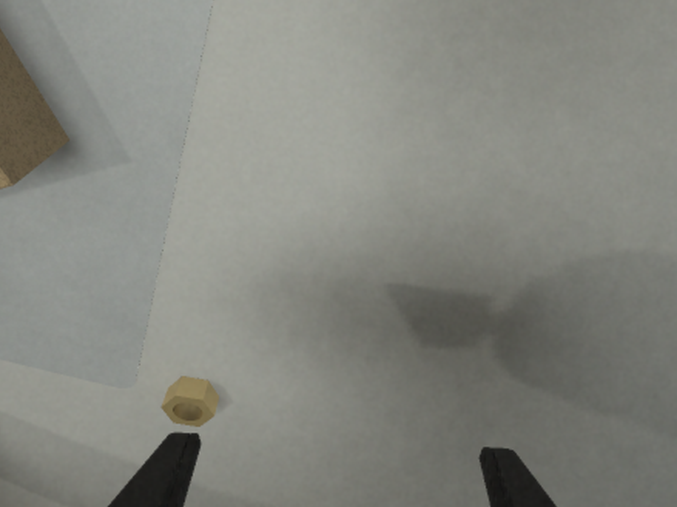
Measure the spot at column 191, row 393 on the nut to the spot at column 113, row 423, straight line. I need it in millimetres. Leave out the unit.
75
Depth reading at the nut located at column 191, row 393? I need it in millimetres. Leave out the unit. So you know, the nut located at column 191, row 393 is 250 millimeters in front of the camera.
250
